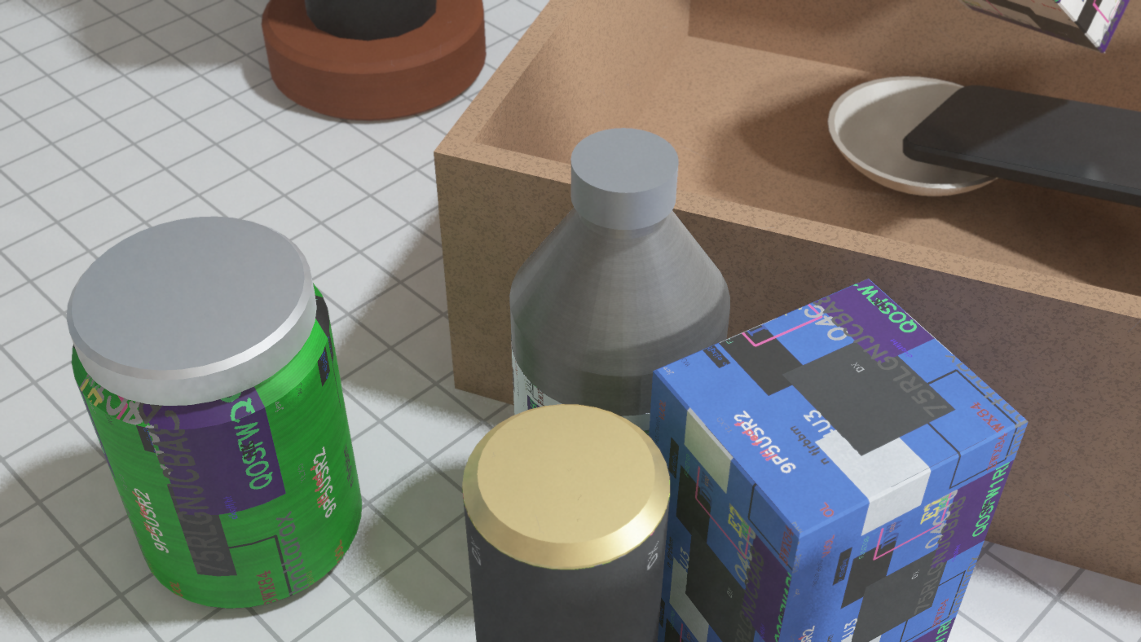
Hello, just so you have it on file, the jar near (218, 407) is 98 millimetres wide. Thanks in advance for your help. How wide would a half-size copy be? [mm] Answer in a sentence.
That would be 49 mm.
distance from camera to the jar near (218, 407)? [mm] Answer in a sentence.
That's 489 mm.
